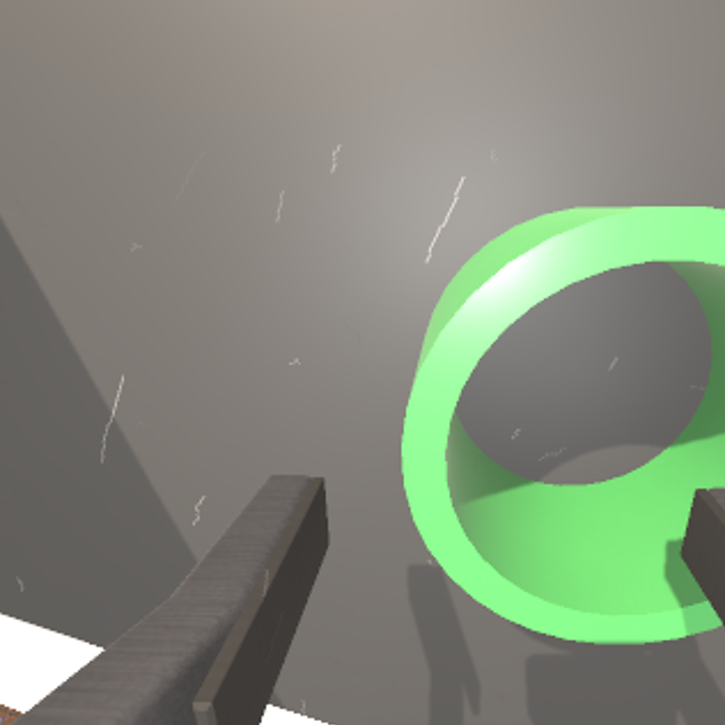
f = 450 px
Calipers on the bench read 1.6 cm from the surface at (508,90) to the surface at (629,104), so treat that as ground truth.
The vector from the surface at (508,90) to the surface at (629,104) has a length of 1.6 cm.
